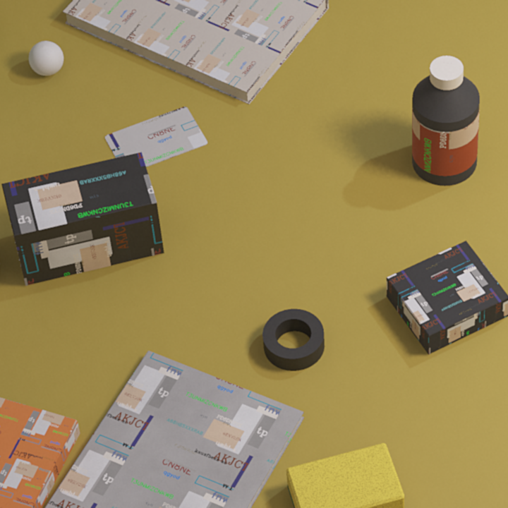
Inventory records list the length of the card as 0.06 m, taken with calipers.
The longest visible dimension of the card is 0.06 m.
